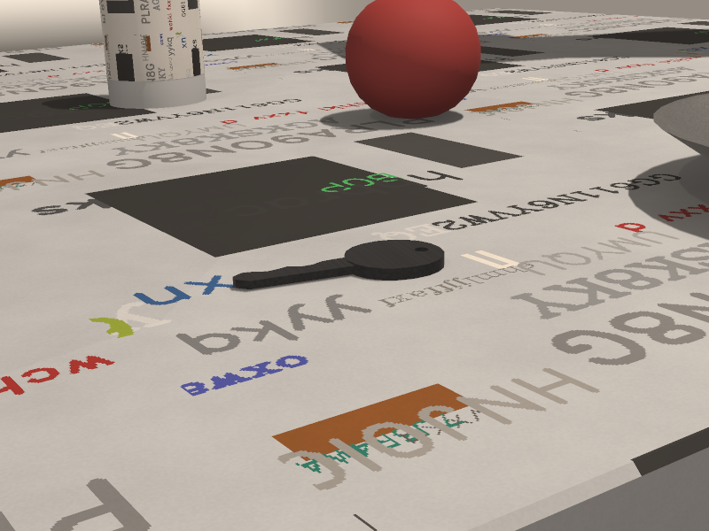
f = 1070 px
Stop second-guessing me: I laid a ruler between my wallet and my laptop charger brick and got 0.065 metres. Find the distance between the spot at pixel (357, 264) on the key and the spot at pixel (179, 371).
approx. 0.073 metres
